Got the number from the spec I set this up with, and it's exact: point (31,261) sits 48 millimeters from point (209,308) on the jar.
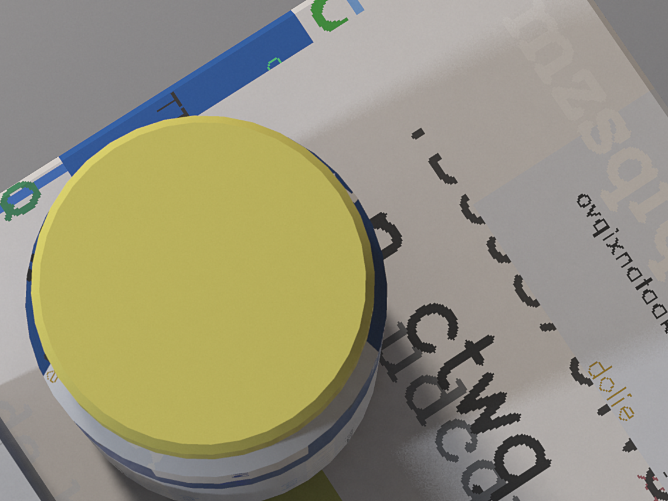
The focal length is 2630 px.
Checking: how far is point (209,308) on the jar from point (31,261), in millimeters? 48 millimeters
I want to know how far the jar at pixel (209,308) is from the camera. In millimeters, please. 580 millimeters
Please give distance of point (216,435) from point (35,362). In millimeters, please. 128 millimeters
